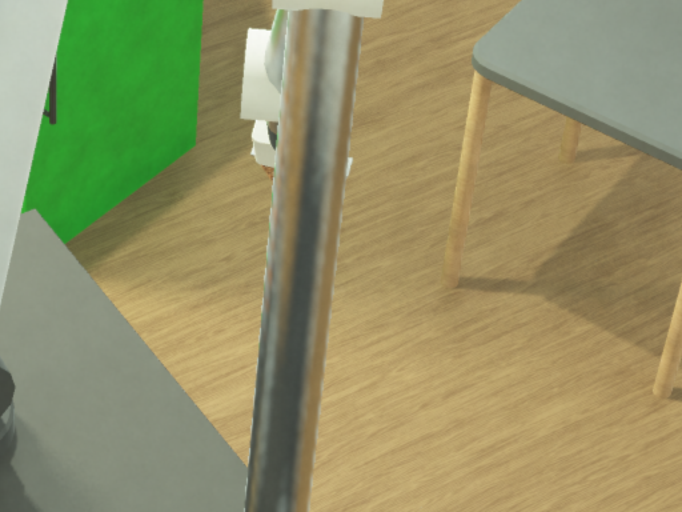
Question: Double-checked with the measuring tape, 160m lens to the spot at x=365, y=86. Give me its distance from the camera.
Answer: Roughly 3.89m. The 160m figure must have the wrong number or unit.

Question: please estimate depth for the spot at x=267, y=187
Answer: 3.68m

